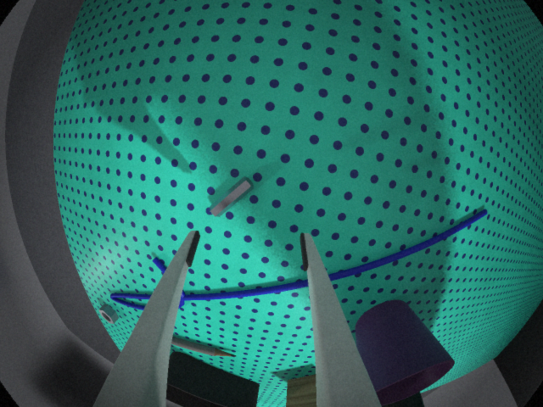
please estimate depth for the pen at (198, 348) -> about 0.175 m
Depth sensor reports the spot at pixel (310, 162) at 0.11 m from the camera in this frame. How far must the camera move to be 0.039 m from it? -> 0.071 m
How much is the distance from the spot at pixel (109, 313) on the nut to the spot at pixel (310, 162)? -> about 0.301 m
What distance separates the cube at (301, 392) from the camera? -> about 0.169 m
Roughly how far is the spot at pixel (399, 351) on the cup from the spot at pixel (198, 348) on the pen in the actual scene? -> about 0.195 m
